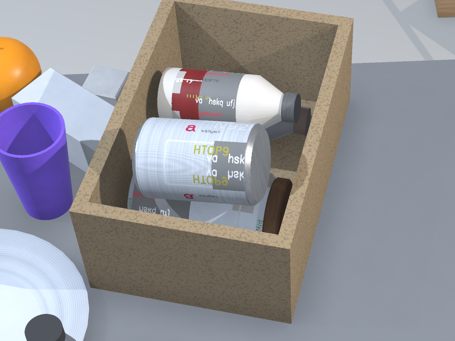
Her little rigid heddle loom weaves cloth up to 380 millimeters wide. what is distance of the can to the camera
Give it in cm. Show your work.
True size ≈ 7.3 cm
Endpoints: (198, 201), (203, 120)
Size in pixels = √((203 - 198)² + (201 - 120)²) = 81 px
Focal length ≈ 1100 px
Distance = focal length · true size / size in pixels = 1100 · 7.3 / 81 = 99.1 cm
